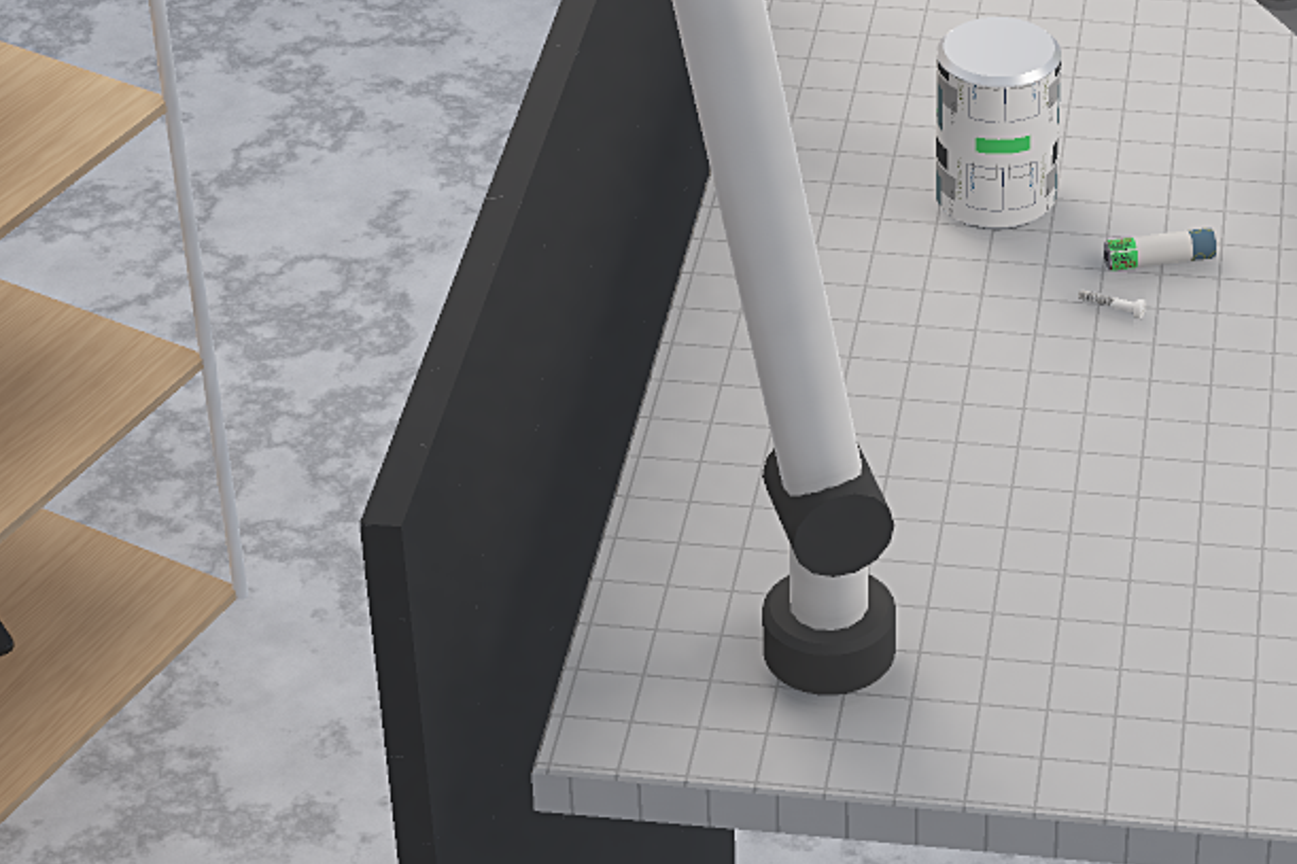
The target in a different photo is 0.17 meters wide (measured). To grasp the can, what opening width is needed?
About 0.07 meters
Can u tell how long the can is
About 0.13 meters
